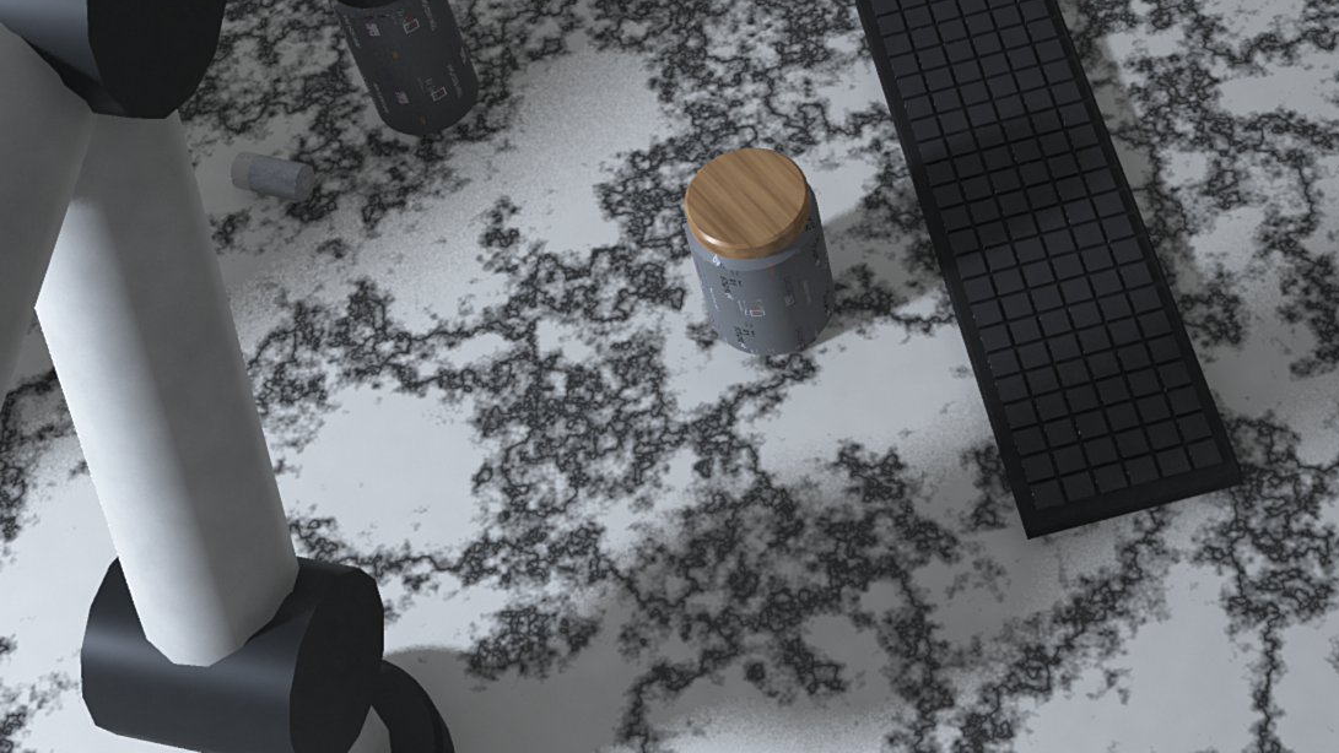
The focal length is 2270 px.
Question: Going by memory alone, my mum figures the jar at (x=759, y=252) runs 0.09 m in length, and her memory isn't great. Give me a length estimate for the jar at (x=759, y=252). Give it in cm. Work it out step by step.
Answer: Distance from the camera: about 138.4 cm
Edges: (734, 150), (785, 352)
Size in the image = sqrt((785 - 734)^2 + (352 - 150)^2) = 208 px
Real size = distance from the camera * size in the image / focal length = 138.4 * 208 / 2270 = 12.7 cm
